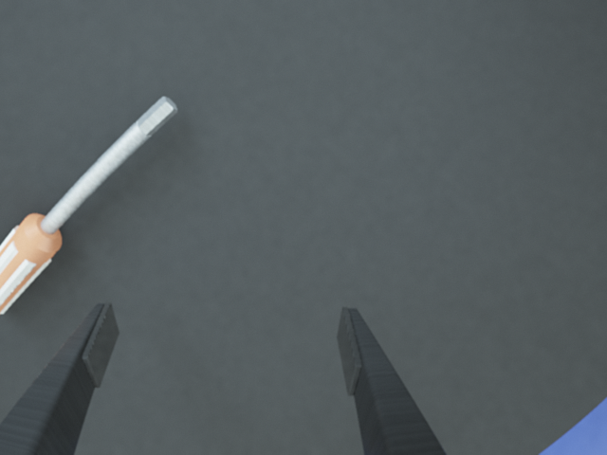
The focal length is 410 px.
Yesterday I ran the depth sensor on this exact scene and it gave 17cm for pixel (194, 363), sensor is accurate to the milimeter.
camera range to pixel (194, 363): 17cm.
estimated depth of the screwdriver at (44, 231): 11.3cm.
